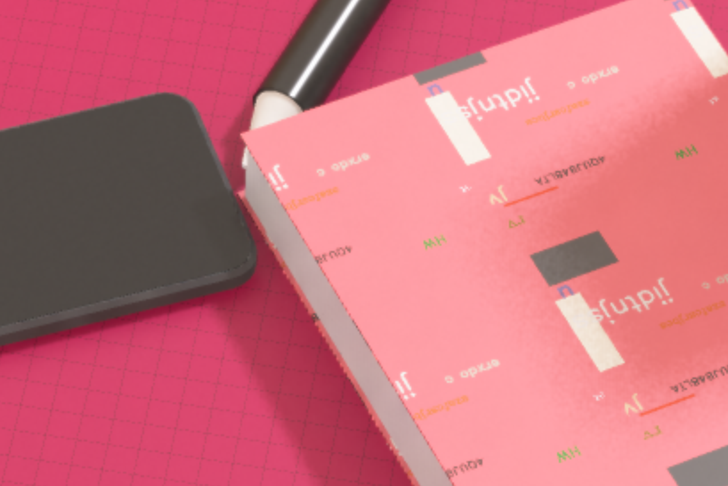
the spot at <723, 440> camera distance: 1.32 m.
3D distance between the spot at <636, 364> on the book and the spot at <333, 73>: 0.14 m.
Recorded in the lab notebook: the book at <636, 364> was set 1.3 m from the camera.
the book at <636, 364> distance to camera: 1.3 m.
